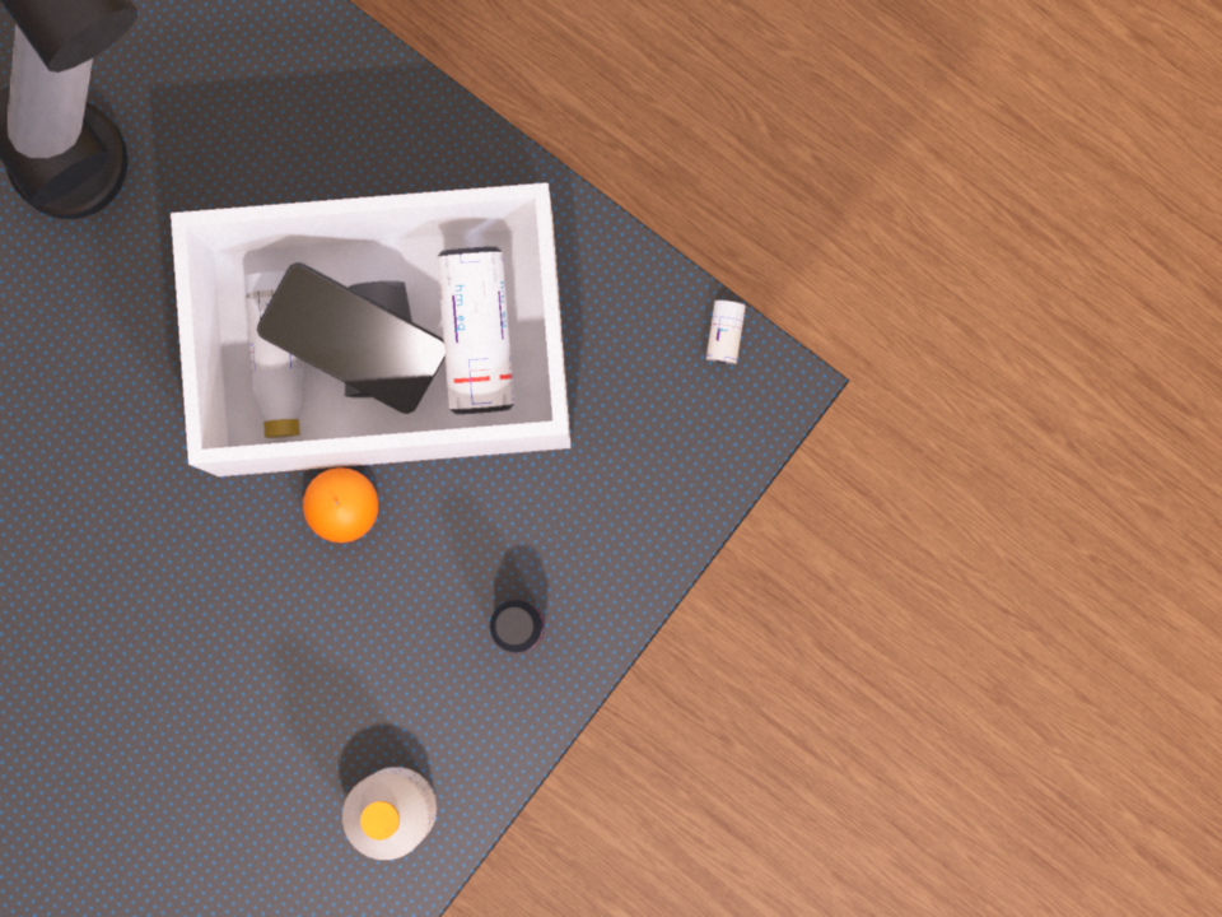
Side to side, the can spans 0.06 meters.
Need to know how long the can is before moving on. About 0.15 meters
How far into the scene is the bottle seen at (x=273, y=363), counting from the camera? About 2.77 meters
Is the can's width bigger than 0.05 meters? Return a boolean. True
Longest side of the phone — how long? About 0.17 meters
